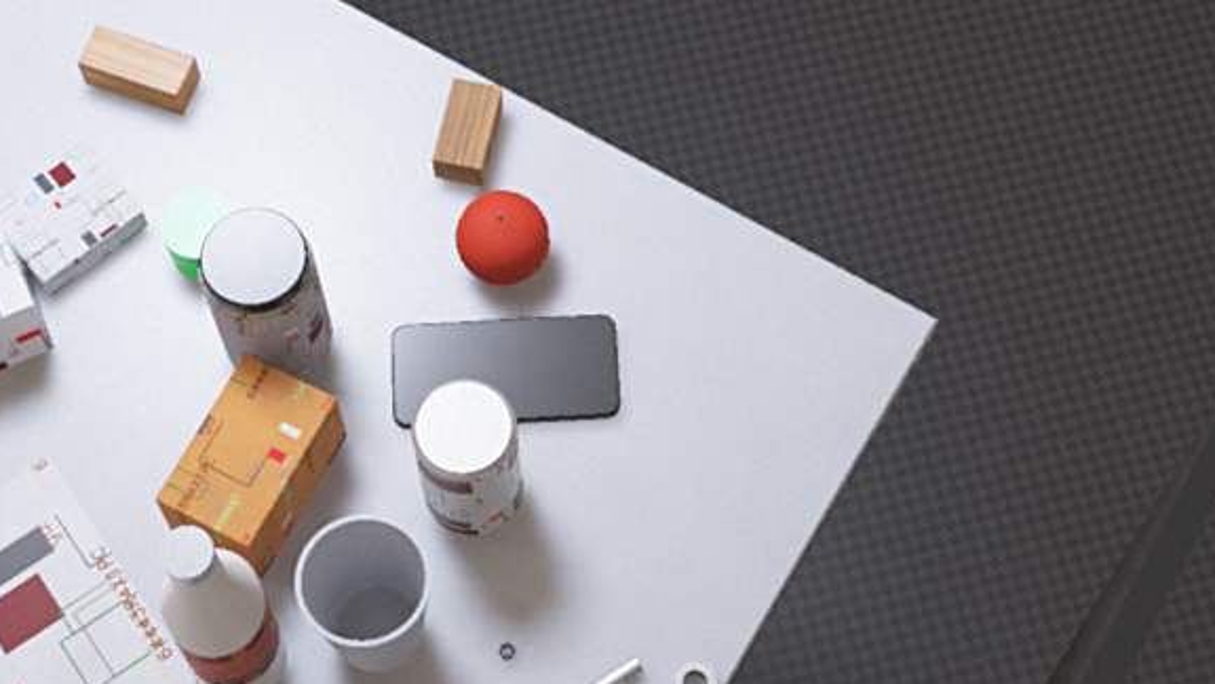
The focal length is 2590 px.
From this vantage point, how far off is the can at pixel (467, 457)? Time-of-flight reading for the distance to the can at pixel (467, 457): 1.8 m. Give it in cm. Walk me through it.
Distance from the camera ≈ 180.0 cm (from the question)
Answer: 180.0 cm
